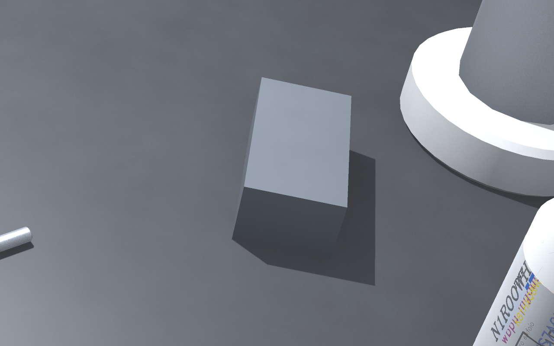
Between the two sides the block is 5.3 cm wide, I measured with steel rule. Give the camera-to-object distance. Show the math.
Real span ≈ 5.3 cm (your figure)
Opposite edges: (245, 158), (348, 178)
Apparent span = √((348 − 245)² + (178 − 158)²) = 105 px
Focal length ≈ 1020 px
Distance from the camera = focal length × real span / apparent span = 1020 × 5.3 / 105 = 51.5 cm
